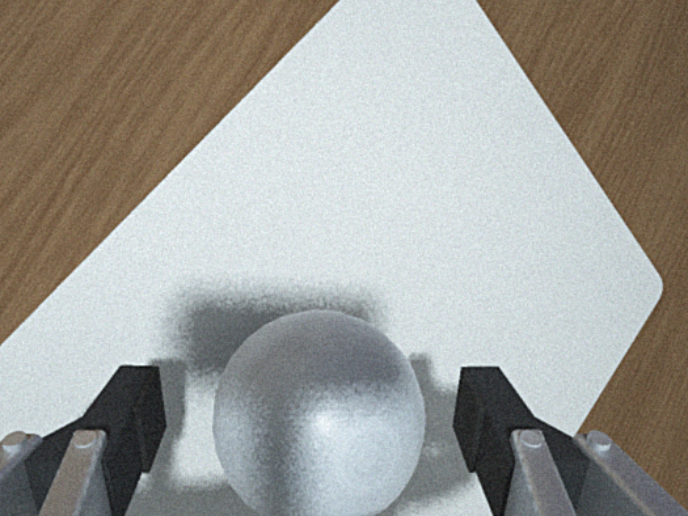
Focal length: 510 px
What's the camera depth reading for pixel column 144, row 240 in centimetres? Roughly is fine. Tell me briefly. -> Looks like 17 cm.
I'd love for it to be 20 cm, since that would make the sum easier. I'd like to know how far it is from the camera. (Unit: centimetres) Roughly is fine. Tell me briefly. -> Looks like 17 cm.
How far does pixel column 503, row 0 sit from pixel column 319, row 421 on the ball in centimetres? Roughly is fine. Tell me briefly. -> Approximately 20 cm.
